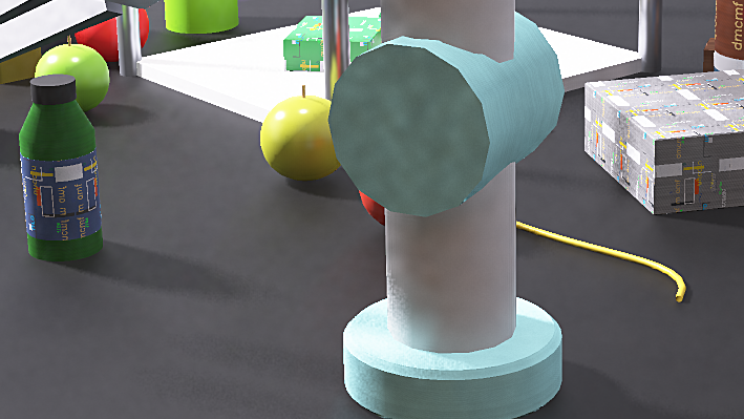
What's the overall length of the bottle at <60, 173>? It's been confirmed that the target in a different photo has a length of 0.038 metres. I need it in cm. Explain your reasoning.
Distance ≈ 125.4 cm
Opposite edges: (52, 74), (66, 260)
Size in the image = √((66 − 52)² + (260 − 74)²) = 187 px
Focal length ≈ 1860 px
True size = distance × size in the image / focal length = 125.4 × 187 / 1860 = 12.6 cm
